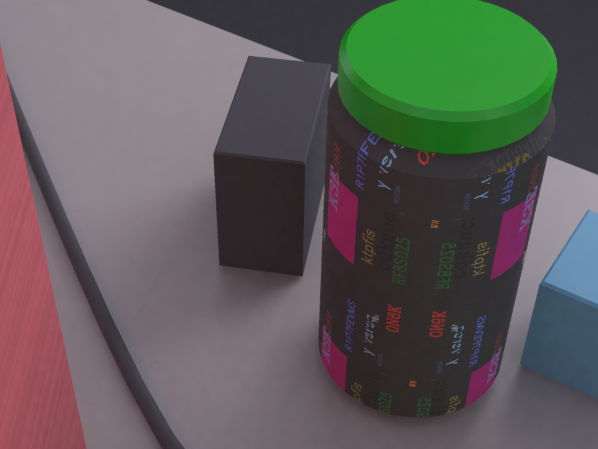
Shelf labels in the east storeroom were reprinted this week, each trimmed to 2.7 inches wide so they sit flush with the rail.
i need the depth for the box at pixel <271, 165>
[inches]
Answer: Along the camera's viewing axis, the box at pixel <271, 165> is 15.5 inches out.
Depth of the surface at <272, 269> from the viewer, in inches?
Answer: The surface at <272, 269> sits 16.9 inches from the camera.
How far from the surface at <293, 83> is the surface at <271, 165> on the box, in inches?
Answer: The distance from the surface at <271, 165> on the box to the surface at <293, 83> is 1.9 inches.
